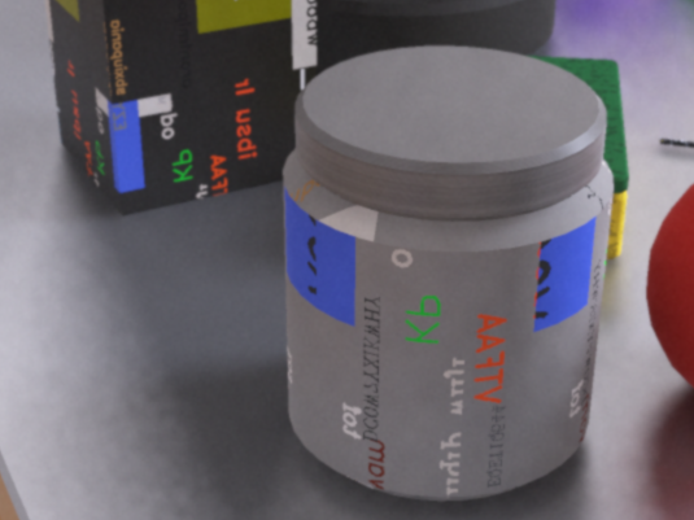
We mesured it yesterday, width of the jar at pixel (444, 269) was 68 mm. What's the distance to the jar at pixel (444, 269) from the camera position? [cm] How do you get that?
Actual size ≈ 6.8 cm (from the question)
Endpoints: (286, 272), (603, 272)
Size in the image = 603 - 286 = 317 px
Focal length ≈ 1470 px
Distance = focal length × actual size / size in the image = 1470 × 6.8 / 317 = 31.5 cm
